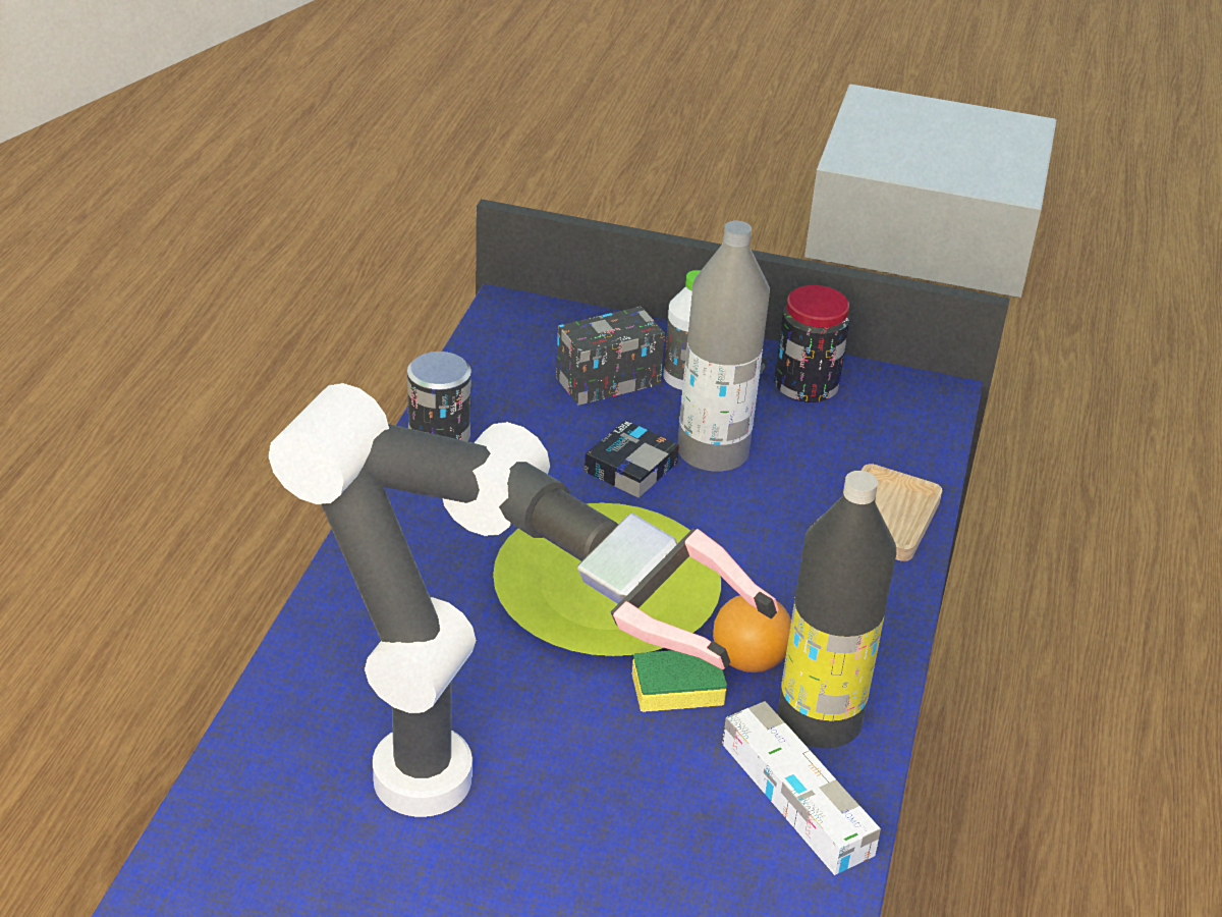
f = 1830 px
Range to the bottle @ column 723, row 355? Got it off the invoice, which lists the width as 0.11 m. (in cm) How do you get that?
Actual size ≈ 11.0 cm (given)
Edges: (687, 341), (762, 350)
Size in the image = sqrt((762 - 687)^2 + (350 - 341)^2) = 76 px
Distance from the camera = focal length * actual size / size in the image = 1830 * 11.0 / 76 = 264.9 cm
